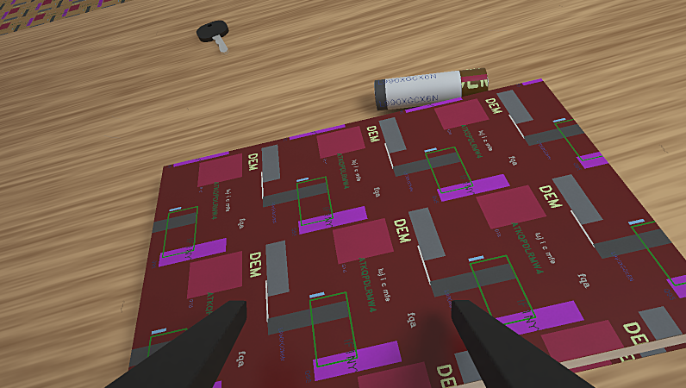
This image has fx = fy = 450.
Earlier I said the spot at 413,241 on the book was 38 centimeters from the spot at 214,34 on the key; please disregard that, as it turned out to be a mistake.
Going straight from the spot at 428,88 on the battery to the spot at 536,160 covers 8 centimeters.
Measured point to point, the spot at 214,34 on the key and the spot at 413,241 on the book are 27 centimeters apart.
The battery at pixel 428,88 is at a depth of 26 centimeters.
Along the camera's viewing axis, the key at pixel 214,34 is 37 centimeters out.
